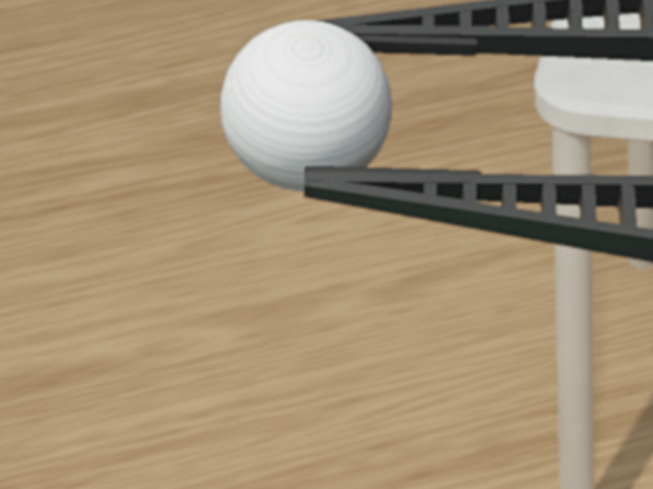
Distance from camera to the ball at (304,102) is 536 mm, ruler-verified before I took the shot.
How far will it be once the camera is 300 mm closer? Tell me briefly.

That would be 236 mm.

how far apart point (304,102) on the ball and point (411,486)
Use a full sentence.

A straight line from point (304,102) on the ball to point (411,486) would be 1535 mm long.

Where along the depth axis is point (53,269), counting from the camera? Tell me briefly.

The camera sees point (53,269) at a depth of 2322 mm.

